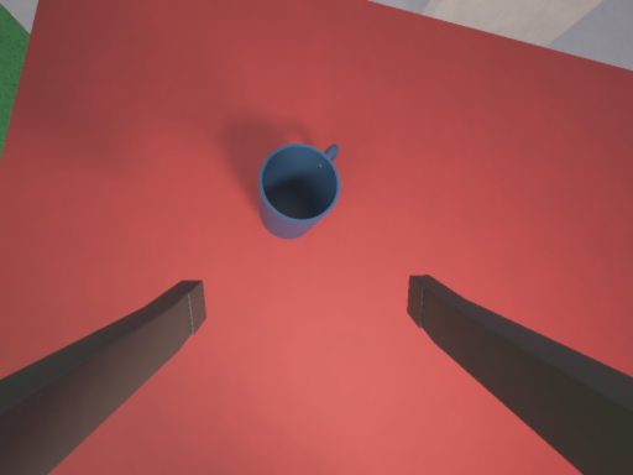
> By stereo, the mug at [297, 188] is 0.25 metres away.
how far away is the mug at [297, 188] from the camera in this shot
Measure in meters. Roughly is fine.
0.25 metres.
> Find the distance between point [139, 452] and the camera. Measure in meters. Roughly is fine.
0.2 metres.
